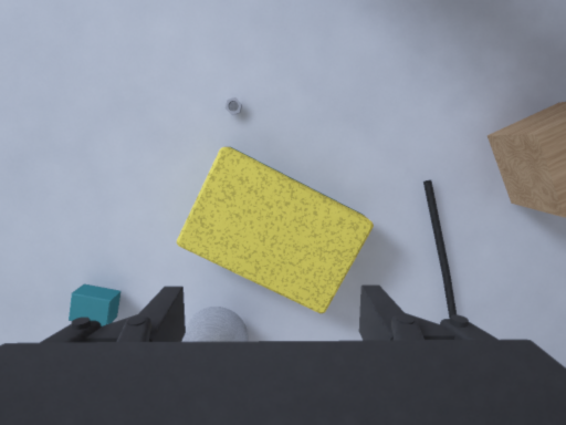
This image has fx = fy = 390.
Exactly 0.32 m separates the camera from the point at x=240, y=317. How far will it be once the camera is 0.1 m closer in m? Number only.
0.22
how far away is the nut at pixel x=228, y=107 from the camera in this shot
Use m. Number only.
0.283
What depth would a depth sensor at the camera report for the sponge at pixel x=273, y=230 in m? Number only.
0.277
